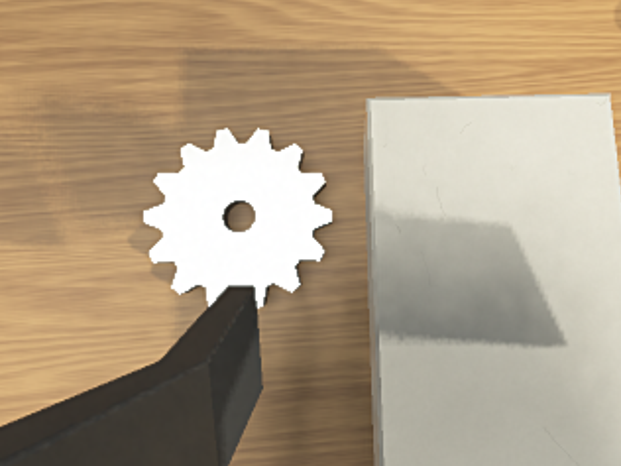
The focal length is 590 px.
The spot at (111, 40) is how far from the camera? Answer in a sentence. The depth is 192 mm.
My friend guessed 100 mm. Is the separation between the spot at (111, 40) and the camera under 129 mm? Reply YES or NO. NO
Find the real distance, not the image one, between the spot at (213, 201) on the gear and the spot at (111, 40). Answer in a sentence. It comes to 63 mm.
